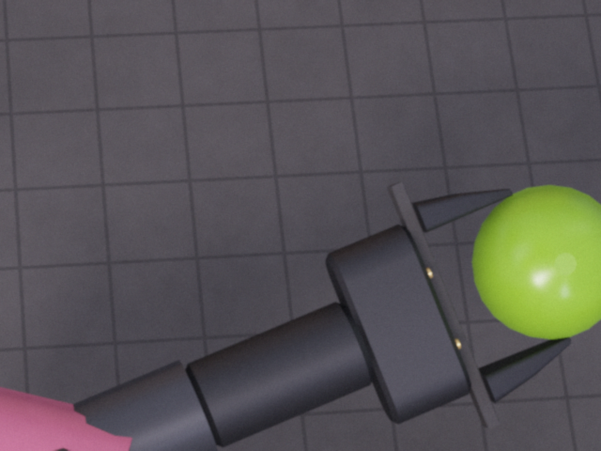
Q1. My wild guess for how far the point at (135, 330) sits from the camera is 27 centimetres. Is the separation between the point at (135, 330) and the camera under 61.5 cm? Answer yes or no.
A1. no

